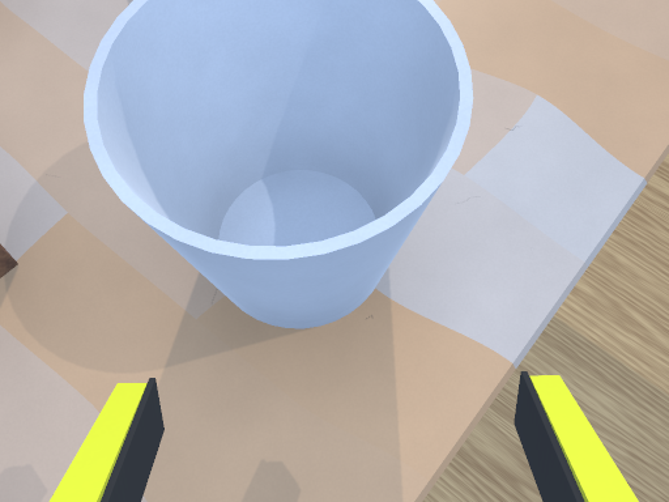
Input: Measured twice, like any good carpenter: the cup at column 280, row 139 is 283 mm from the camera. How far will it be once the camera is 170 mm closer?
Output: 113 mm.
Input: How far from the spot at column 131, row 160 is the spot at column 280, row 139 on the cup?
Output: Approximately 92 mm.
